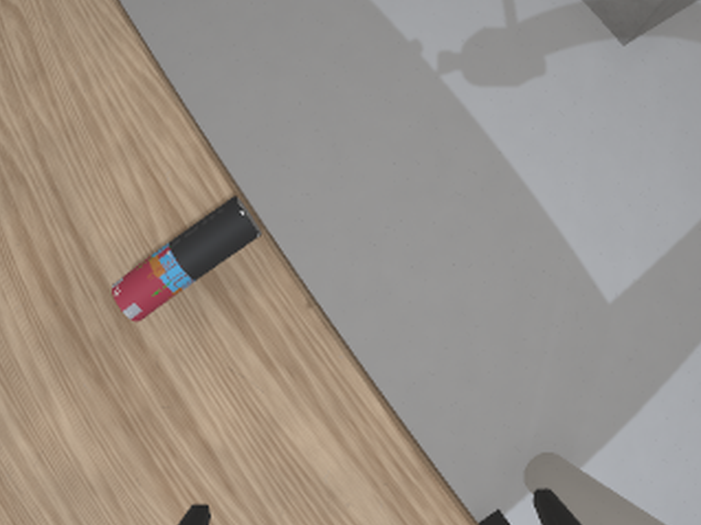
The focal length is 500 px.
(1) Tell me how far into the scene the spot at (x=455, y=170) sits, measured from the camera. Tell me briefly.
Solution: The spot at (x=455, y=170) is at a depth of 0.941 m.
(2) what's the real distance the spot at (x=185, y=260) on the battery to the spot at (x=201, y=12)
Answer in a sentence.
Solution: Between the spot at (x=185, y=260) on the battery and the spot at (x=201, y=12), the distance is 1.031 m.
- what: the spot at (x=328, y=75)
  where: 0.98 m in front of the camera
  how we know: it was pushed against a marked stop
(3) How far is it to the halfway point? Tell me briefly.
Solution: It works out to 0.49 m.
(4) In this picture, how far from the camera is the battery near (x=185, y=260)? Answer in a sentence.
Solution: Seen from the camera, the battery near (x=185, y=260) lies at a depth of 0.204 m.
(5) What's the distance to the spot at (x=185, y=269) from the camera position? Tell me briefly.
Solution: The scene depth at the spot at (x=185, y=269) is 0.205 m.
